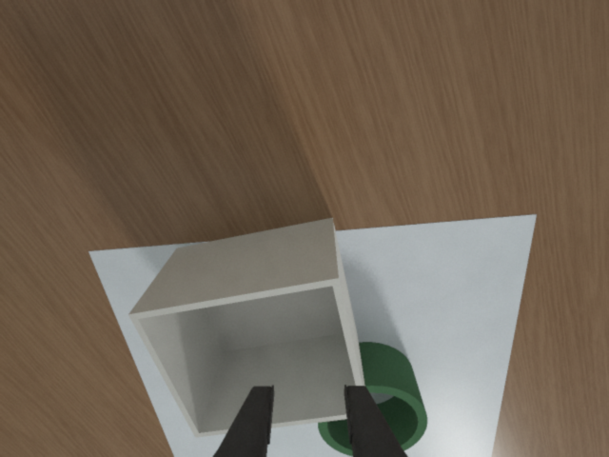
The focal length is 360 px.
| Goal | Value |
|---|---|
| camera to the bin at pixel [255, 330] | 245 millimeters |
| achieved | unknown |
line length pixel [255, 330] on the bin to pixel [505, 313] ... 217 millimeters
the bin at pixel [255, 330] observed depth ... 319 millimeters
